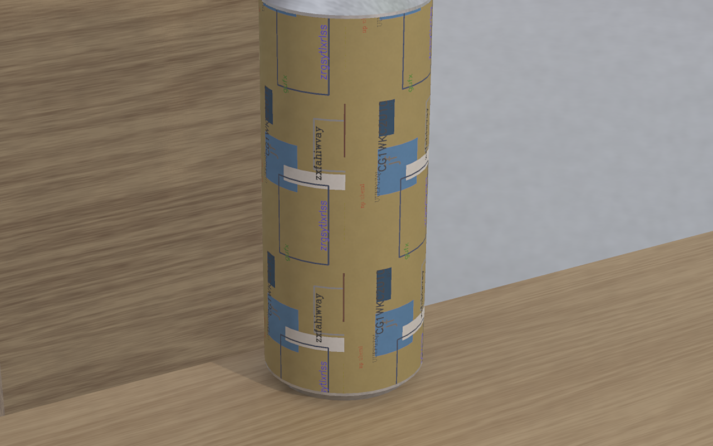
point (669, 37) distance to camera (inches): 130
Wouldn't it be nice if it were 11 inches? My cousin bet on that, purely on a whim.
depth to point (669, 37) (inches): 130
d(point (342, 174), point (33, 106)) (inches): 45
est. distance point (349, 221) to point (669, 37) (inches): 115
